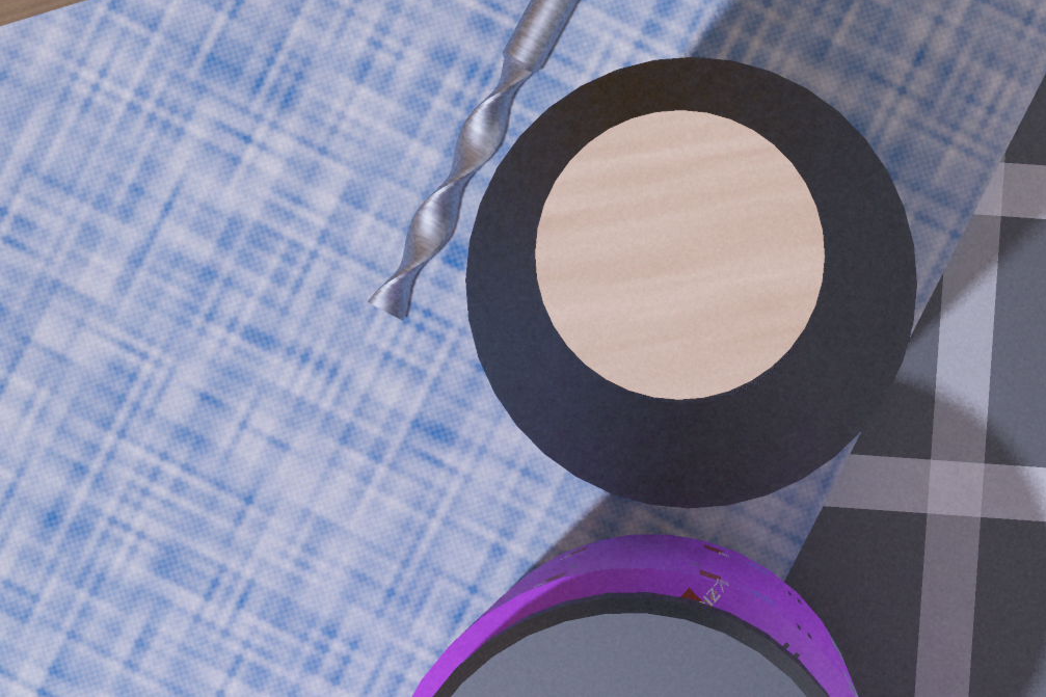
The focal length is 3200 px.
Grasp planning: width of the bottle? Just about 5.9 cm.
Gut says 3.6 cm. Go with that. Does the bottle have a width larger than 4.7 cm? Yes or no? yes
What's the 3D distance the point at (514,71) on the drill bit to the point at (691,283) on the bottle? Roughly 23.2 cm in a straight line.
